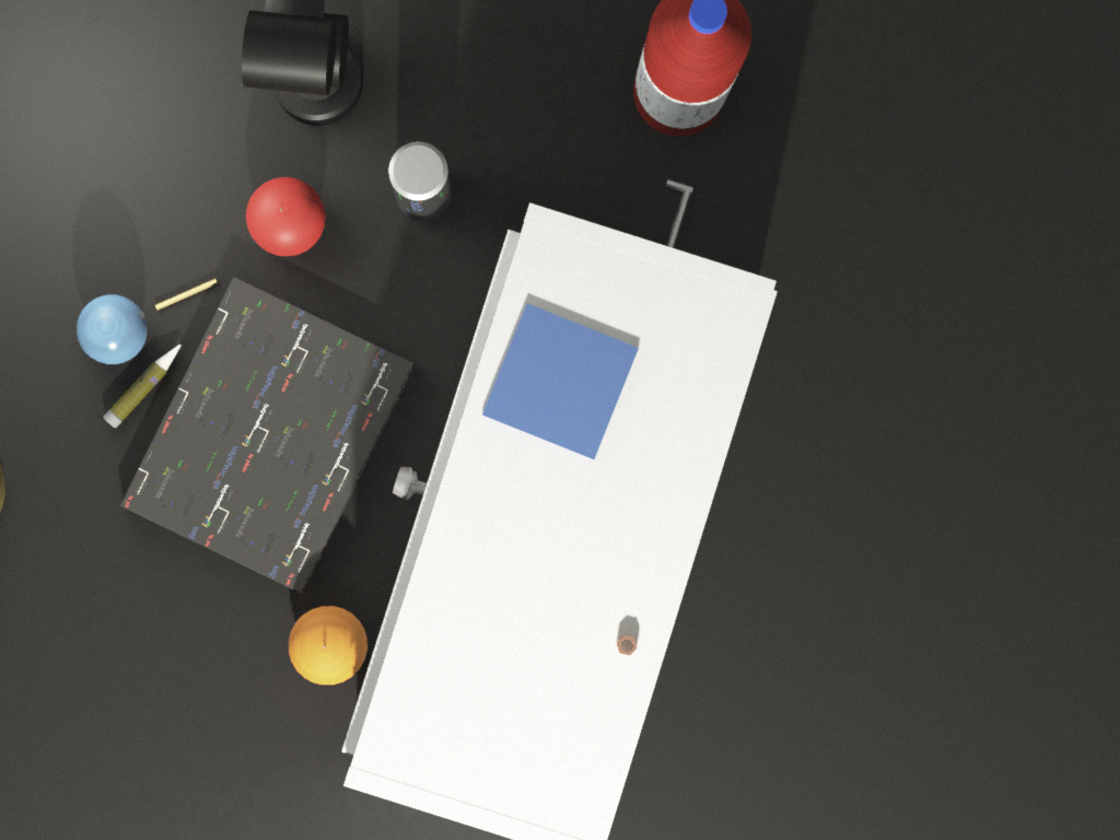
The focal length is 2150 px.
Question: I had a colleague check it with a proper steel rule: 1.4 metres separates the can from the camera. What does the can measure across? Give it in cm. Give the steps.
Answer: Depth = 140.0 cm (as stated)
Opposite edges: (393, 190), (447, 172)
Span in pixels = sqrt((447 - 393)^2 + (190 - 172)^2) = 57 px
Real span = depth * span in pixels / focal length = 140.0 * 57 / 2150 = 3.7 cm
